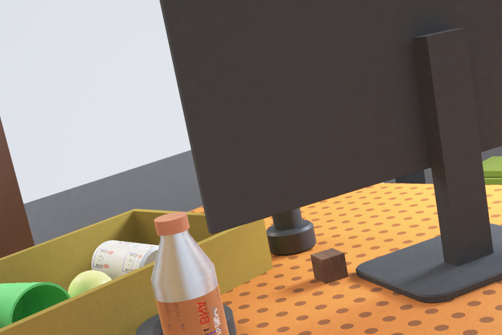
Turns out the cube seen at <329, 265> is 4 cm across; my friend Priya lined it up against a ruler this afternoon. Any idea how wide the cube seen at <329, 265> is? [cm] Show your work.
Physical size ~ 4.0 cm (from the question)
There's nothing to calculate: the width is 4.0 cm.
